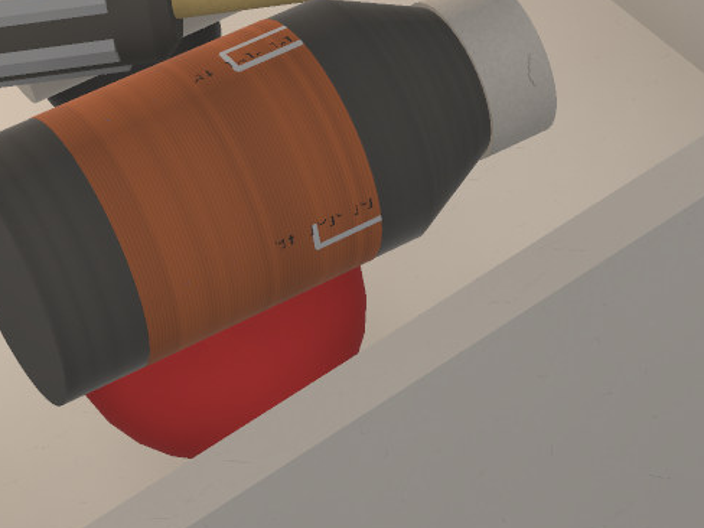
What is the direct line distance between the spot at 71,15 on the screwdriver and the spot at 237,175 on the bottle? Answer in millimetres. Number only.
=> 53
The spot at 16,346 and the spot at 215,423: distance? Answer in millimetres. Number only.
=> 43
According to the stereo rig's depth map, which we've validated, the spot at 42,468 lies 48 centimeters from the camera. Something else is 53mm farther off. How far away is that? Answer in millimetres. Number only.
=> 533
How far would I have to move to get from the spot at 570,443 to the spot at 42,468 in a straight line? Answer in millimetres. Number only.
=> 174
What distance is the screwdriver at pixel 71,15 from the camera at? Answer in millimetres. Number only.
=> 423
